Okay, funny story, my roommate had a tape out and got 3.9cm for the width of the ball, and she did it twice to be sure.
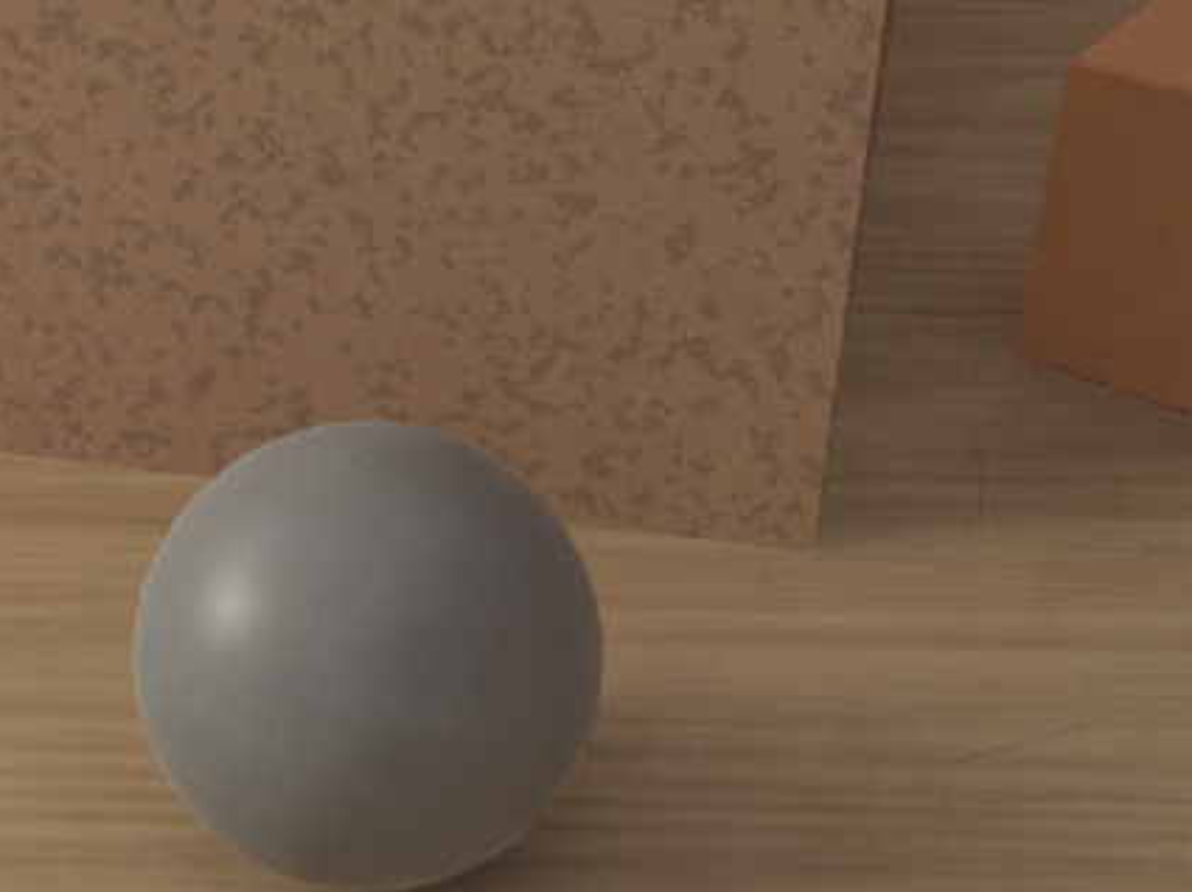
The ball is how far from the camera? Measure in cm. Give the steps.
Actual size = 3.9 cm (given)
Endpoints: (133, 656), (601, 656)
Size in pixels = 601 − 133 = 468 px
Focal length ≈ 2130 px
Depth = focal length × actual size ÷ size in pixels = 2130 × 3.9 ÷ 468 = 17.8 cm
